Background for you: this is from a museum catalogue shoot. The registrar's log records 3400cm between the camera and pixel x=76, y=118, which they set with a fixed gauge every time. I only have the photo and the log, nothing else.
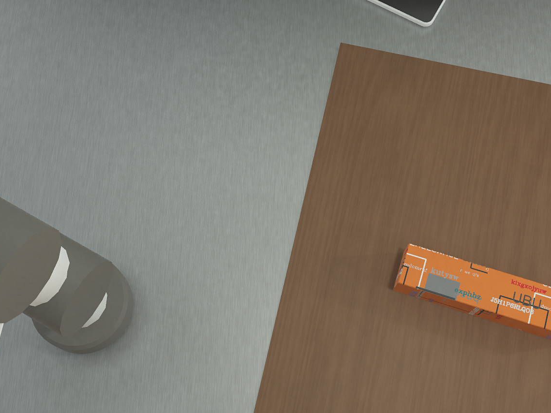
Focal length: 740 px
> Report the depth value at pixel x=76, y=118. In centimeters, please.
I think there's been a mix-up: it looks like 91cm, not 3400cm.
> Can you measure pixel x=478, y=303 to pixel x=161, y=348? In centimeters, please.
35cm
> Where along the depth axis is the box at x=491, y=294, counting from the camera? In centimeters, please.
79cm
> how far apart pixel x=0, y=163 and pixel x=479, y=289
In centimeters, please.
57cm
